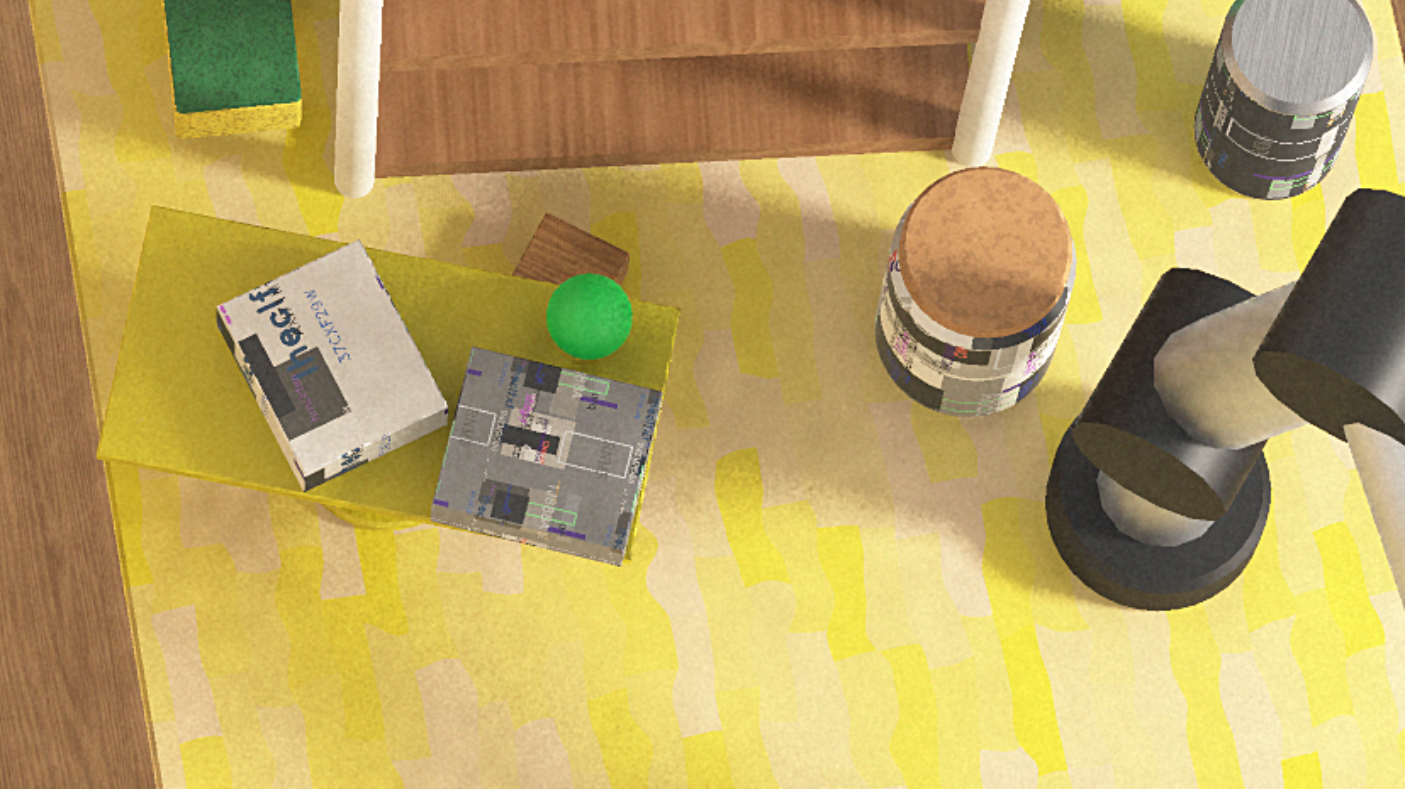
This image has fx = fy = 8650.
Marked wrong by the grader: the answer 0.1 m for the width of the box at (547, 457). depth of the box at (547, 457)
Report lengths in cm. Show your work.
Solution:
Physical size ≈ 8.4 cm
Edges: (450, 433), (642, 479)
Size in pixels = √((642 - 450)² + (479 - 433)²) = 197 px
Depth = focal length · physical size / size in pixels = 8650 · 8.4 / 197 = 368.8 cm
